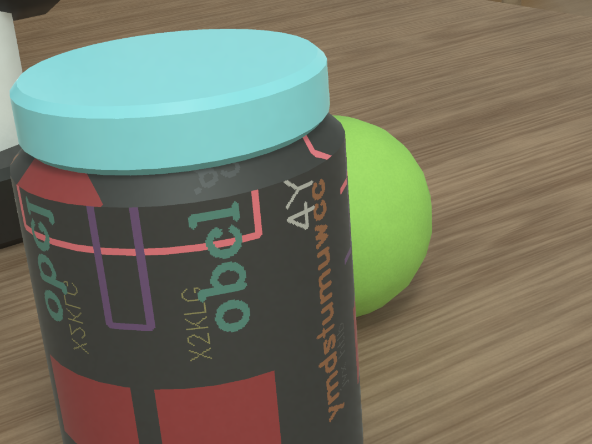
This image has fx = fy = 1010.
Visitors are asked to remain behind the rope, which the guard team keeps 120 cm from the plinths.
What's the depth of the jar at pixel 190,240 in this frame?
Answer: 20.9 cm.
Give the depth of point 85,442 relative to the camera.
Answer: 24.1 cm, roughly.
